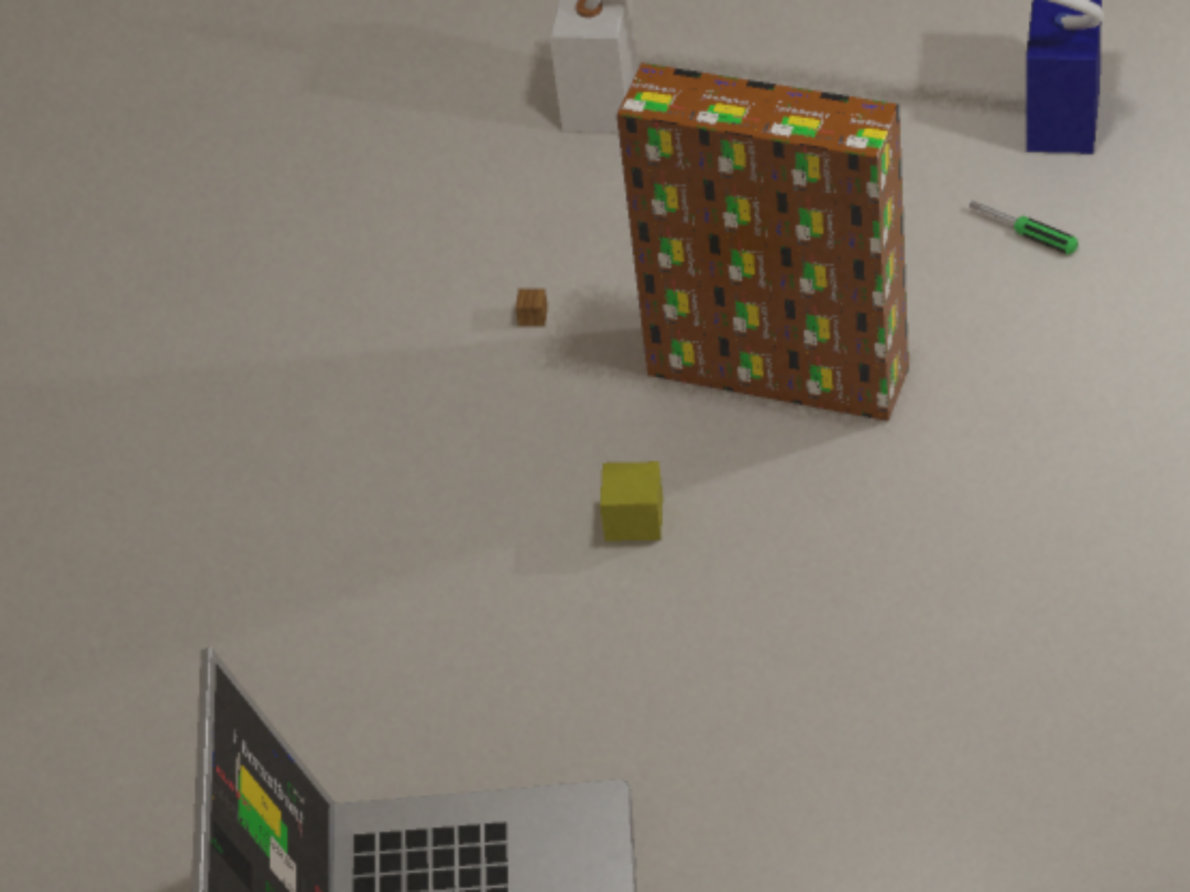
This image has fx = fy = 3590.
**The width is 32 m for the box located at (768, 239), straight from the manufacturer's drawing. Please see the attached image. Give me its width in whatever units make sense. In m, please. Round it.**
32 m can't be right. It looks like about 0.2 m.

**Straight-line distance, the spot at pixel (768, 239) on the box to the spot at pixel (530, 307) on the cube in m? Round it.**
I get 0.3 m.

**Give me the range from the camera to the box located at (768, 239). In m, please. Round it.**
The camera is 2.7 m from the box located at (768, 239).

